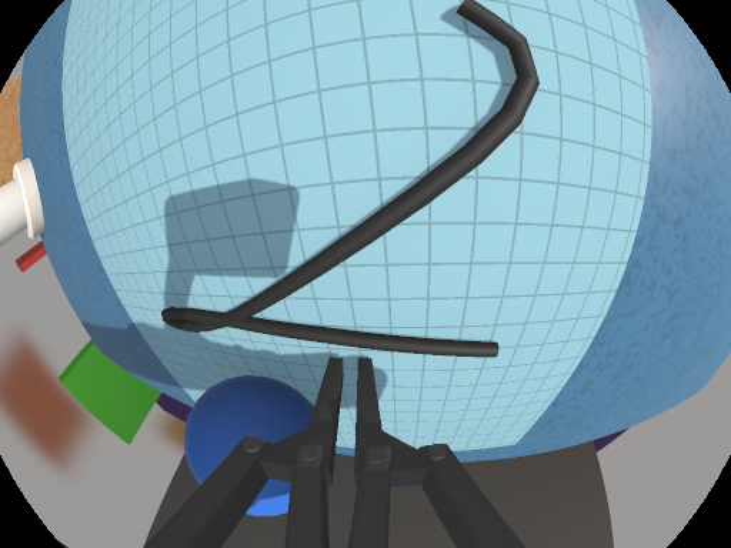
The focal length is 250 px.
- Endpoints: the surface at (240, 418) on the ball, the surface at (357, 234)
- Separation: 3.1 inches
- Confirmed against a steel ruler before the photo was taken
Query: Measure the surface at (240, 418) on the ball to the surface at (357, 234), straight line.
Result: 3.1 inches
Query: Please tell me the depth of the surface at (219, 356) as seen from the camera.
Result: 4.8 inches
